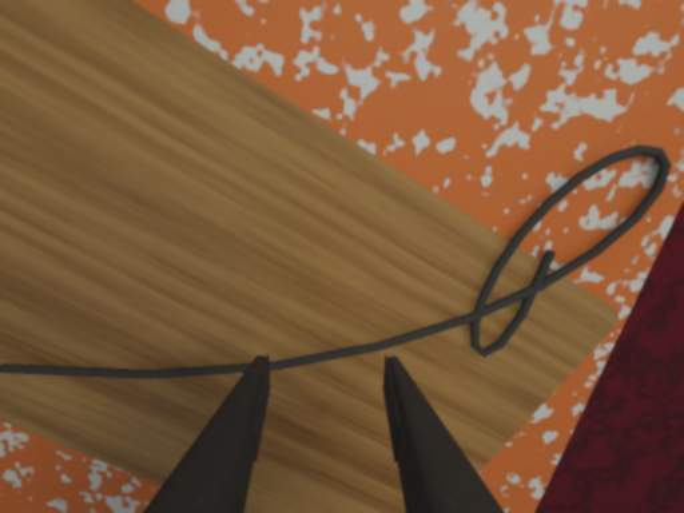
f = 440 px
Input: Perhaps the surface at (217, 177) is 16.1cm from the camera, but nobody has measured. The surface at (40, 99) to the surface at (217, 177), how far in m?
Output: 0.071
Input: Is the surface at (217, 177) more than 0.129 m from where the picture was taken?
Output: yep
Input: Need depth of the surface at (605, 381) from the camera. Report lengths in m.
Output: 1.121
